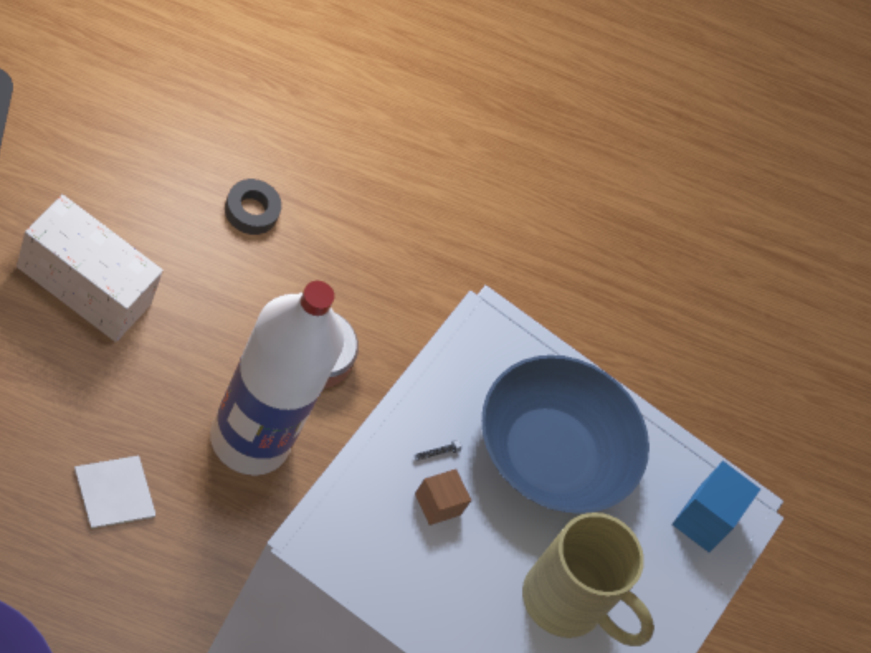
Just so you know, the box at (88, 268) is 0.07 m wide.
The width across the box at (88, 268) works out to 0.07 m.
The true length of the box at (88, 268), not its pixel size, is 0.11 m.
